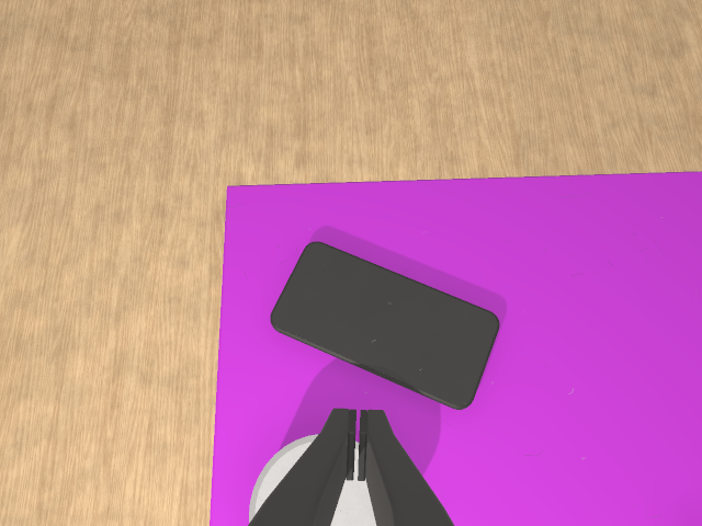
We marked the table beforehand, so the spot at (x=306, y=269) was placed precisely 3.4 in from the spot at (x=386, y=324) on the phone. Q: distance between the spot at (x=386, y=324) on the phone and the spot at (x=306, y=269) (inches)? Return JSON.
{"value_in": 3.4}
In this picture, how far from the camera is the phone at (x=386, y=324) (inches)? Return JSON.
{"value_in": 19.2}
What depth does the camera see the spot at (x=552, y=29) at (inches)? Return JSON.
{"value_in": 79.7}
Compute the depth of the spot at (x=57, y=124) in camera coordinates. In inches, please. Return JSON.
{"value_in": 74.9}
